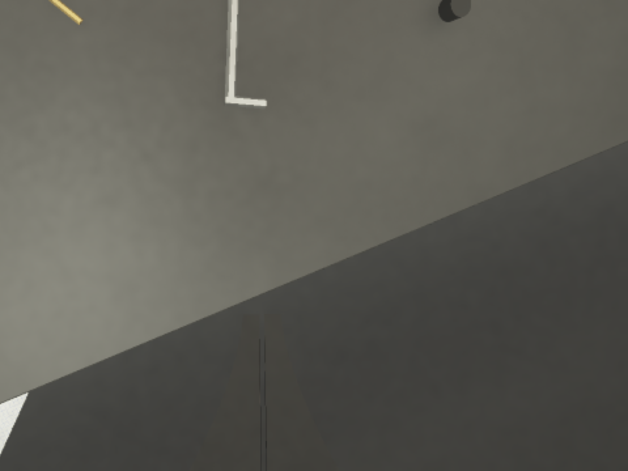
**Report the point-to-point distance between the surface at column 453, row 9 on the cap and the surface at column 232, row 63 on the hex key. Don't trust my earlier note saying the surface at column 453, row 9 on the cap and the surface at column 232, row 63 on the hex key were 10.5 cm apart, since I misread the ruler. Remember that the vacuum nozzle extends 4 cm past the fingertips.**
~19 cm.

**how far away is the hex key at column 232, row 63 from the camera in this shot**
~35 cm.

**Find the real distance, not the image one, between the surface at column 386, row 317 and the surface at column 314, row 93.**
~51.2 cm.

